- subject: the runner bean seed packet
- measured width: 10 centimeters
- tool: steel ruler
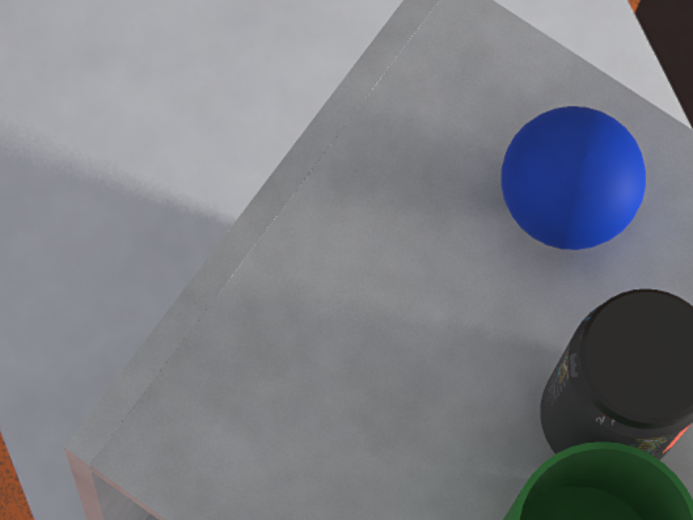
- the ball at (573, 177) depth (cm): 104
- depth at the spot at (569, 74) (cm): 113
